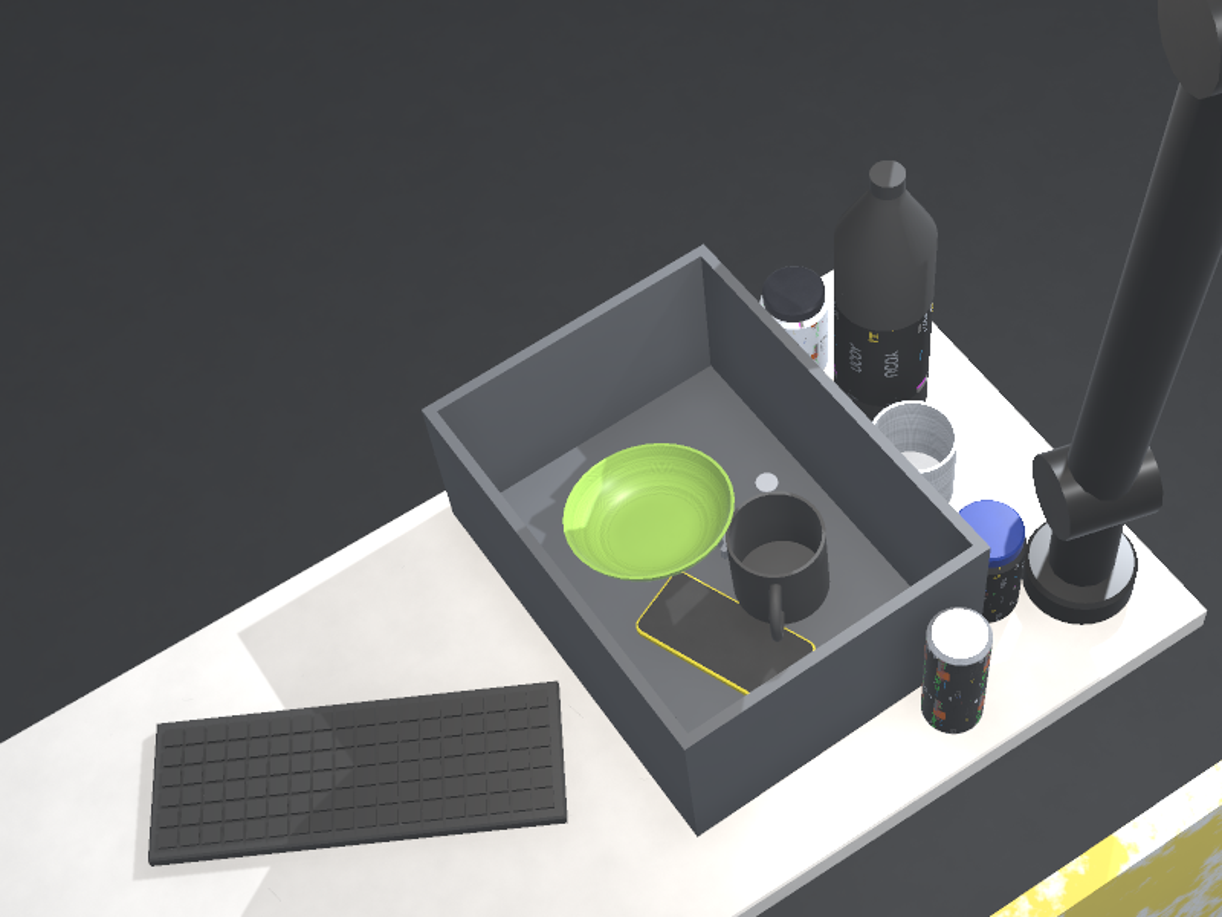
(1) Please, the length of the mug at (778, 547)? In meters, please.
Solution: 0.1 m.
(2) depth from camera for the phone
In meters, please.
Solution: 1.7 m.
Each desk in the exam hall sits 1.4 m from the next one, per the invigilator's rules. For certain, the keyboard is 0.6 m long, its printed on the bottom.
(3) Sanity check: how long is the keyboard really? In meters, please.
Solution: 0.6 m.
